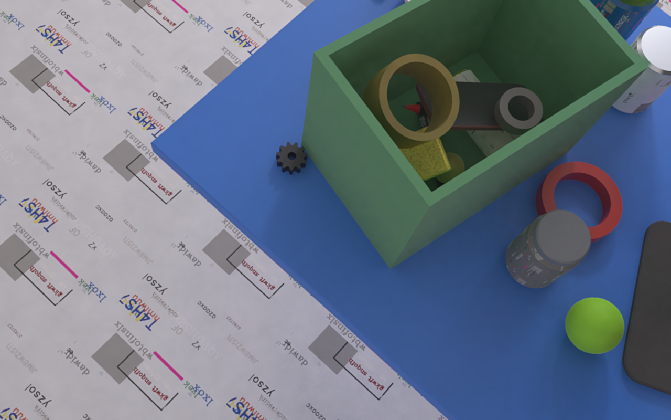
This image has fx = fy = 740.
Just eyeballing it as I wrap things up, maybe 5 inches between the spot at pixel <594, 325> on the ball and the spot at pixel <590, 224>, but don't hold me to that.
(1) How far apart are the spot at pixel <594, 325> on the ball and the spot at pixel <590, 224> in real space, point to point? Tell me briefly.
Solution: Roughly 6.5 inches.
